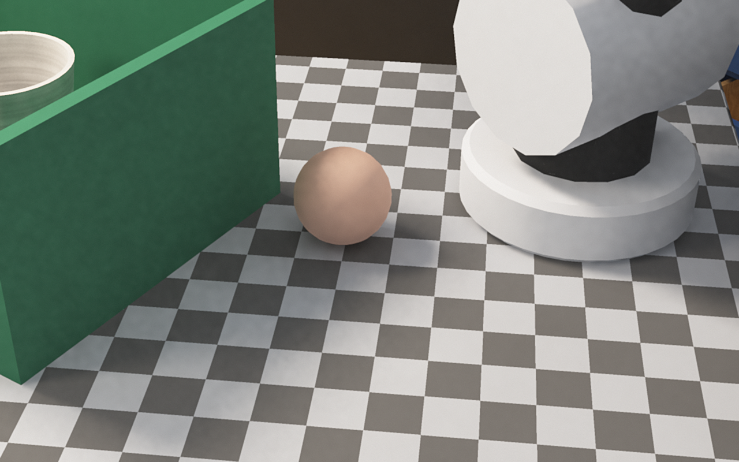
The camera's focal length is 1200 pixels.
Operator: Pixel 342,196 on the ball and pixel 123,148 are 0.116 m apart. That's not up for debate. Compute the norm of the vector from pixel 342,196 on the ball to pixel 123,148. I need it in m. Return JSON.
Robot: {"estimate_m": 0.116}
